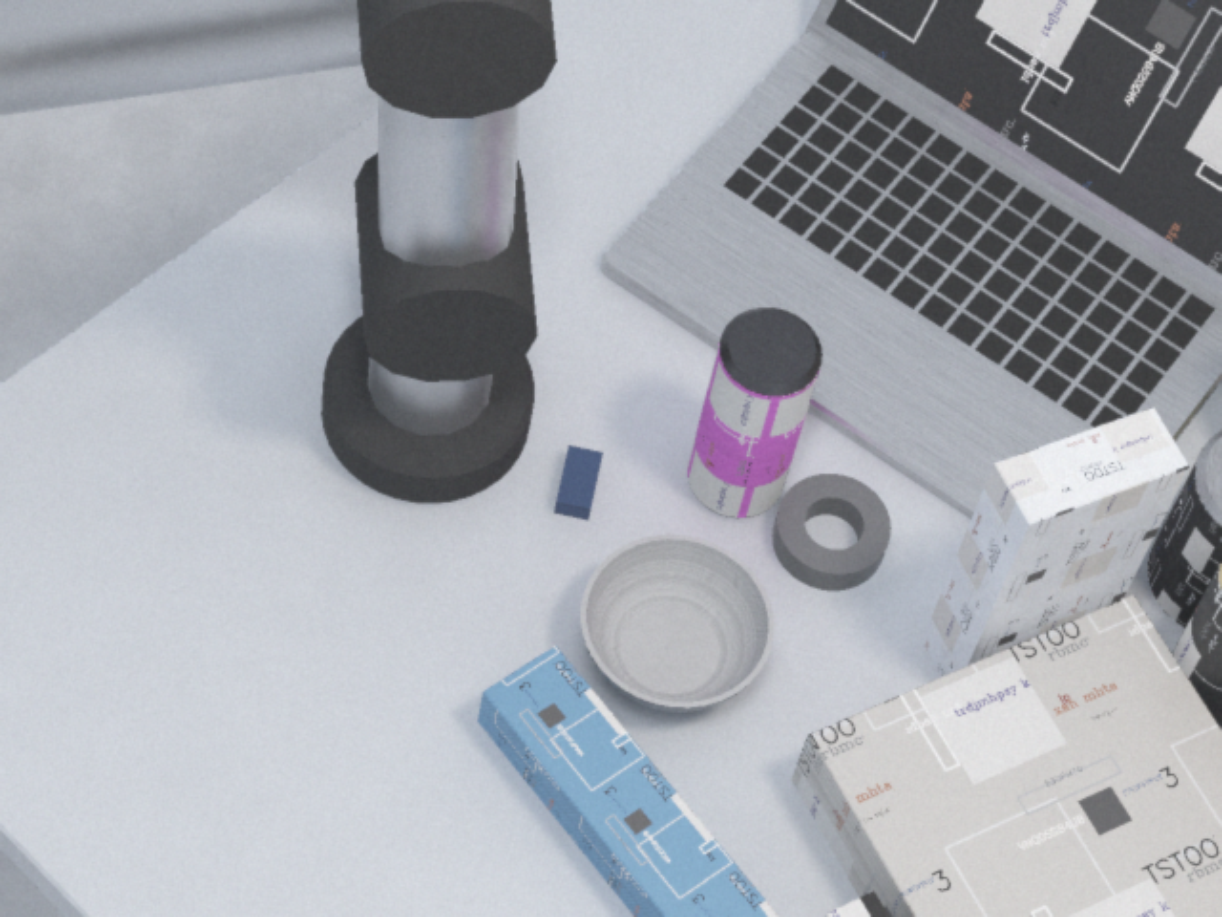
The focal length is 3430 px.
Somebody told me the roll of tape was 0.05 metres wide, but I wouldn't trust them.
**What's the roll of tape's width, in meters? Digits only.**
0.06

